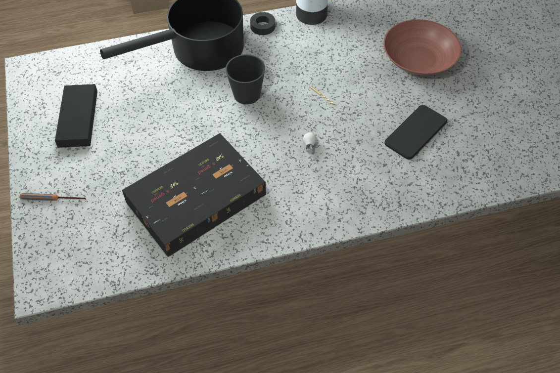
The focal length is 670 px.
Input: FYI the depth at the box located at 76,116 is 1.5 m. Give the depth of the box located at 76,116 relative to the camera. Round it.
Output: 1.5 m
